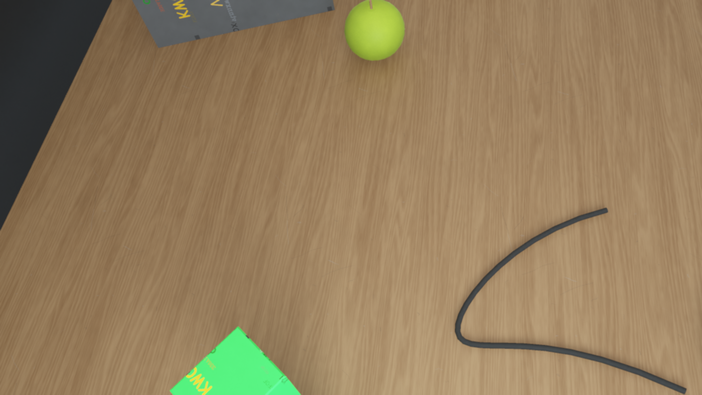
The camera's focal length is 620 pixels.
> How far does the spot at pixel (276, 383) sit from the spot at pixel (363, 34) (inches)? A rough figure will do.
16 in.
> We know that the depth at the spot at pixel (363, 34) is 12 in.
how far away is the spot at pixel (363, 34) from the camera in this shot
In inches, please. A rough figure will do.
12 in.
